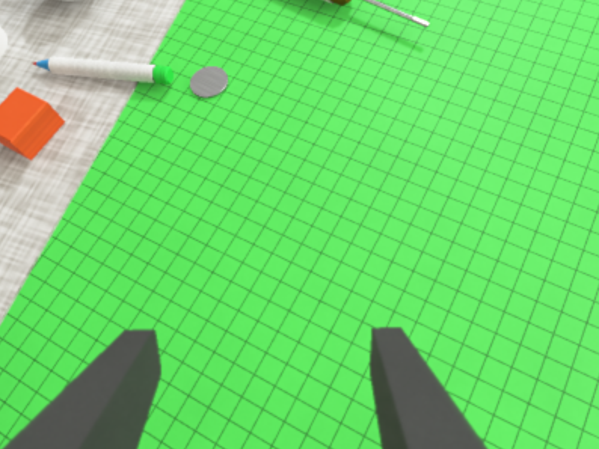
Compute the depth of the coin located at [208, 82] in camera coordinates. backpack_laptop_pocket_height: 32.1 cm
30 cm.
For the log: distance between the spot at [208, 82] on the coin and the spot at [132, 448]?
24 cm.
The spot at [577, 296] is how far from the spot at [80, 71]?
30.3 cm.
